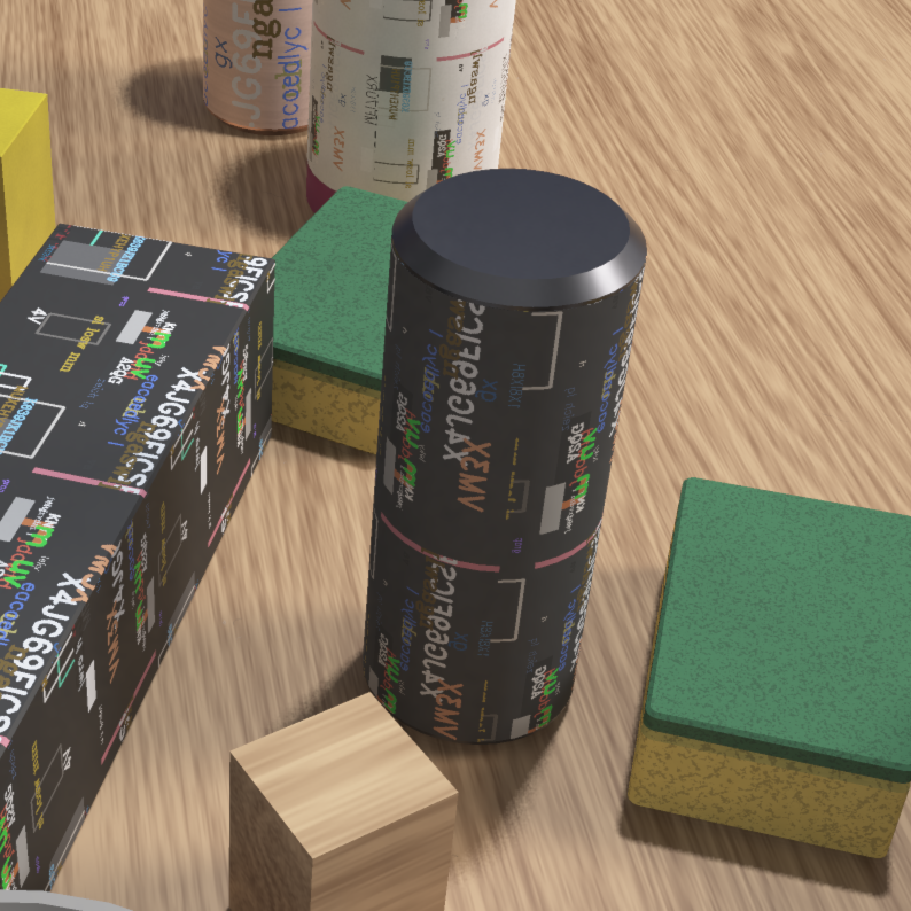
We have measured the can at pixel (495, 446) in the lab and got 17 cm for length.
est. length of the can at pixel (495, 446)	17 cm
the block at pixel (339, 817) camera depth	45 cm
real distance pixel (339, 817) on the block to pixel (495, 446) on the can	10 cm
